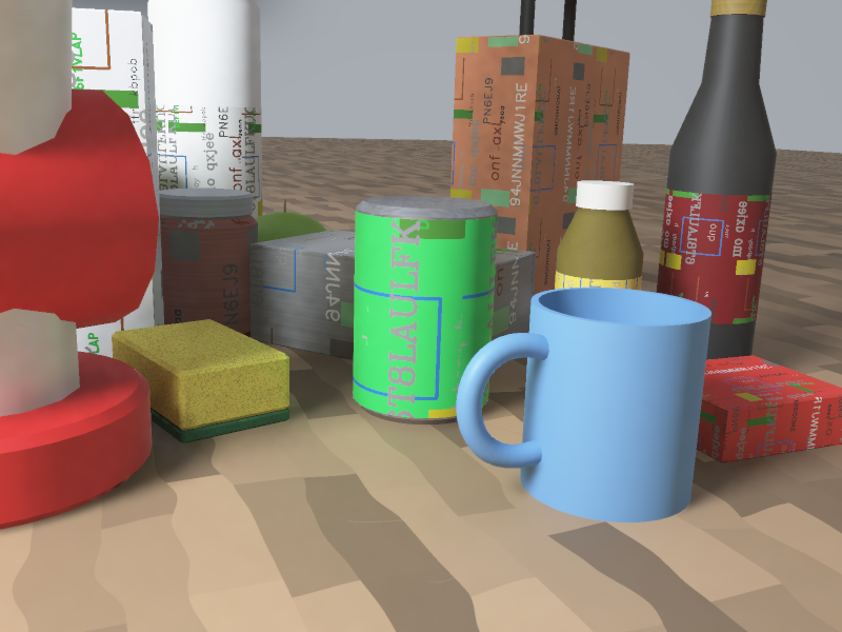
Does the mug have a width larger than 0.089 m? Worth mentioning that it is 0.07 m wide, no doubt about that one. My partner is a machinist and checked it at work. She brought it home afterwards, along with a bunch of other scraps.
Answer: no
